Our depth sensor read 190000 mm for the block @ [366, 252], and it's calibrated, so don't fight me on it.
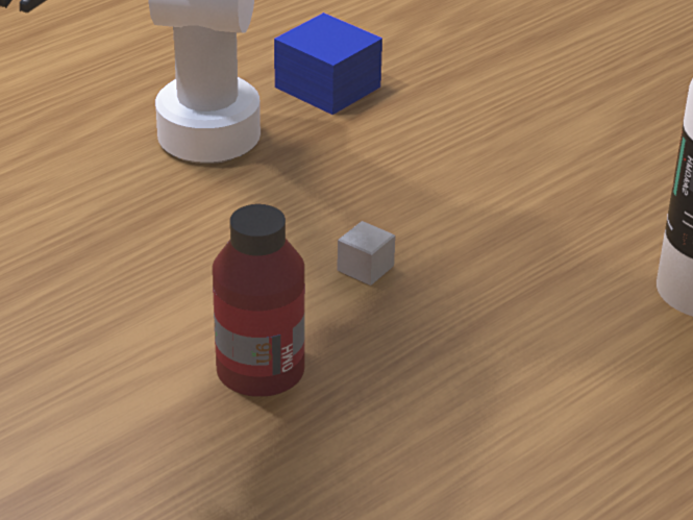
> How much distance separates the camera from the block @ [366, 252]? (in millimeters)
190000 mm can't be right. It looks like about 966 mm.
